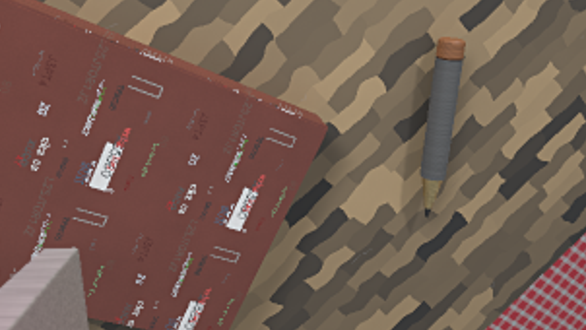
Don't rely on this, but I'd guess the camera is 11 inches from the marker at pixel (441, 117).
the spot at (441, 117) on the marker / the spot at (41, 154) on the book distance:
7 inches
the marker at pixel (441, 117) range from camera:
10 inches
